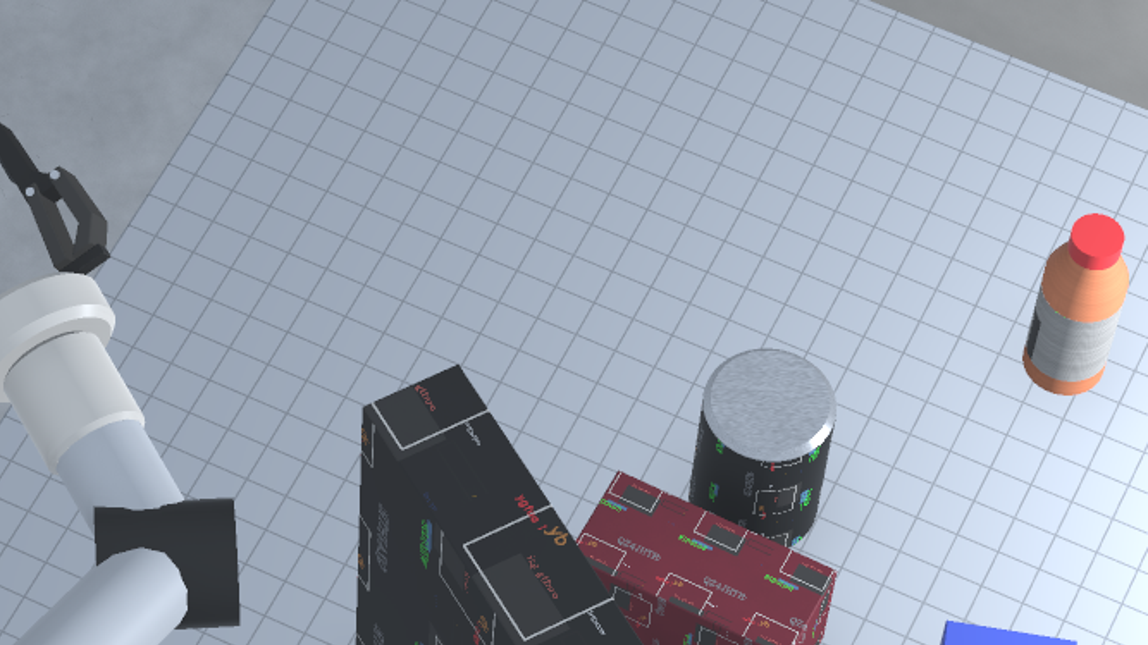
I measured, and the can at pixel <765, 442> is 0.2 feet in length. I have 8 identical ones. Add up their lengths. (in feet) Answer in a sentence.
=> Going by the figure you gave, it's 1.6 feet.
